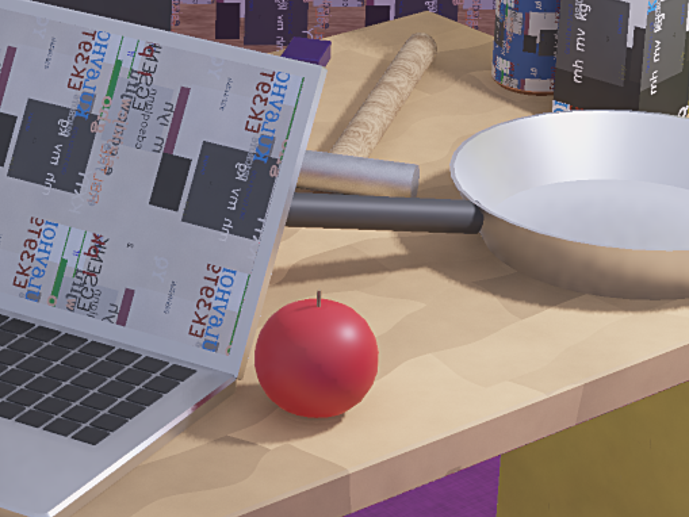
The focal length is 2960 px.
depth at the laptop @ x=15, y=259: 1.8 metres
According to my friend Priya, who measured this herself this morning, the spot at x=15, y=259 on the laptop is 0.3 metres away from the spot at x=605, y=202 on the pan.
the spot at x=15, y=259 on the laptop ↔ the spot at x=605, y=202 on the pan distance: 0.3 metres
